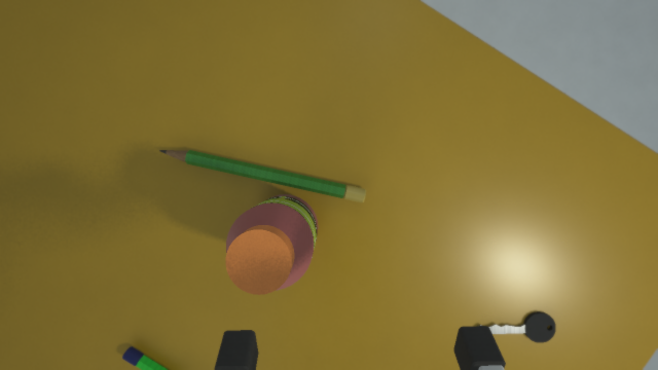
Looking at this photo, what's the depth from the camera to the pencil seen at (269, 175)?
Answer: ~254 mm.
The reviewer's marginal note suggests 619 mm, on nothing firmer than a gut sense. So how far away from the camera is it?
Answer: ~254 mm.
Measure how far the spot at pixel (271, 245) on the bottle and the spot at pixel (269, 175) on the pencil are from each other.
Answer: ~91 mm.
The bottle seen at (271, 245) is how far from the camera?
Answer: ~171 mm.
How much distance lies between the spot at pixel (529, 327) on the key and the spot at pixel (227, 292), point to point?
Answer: ~213 mm.
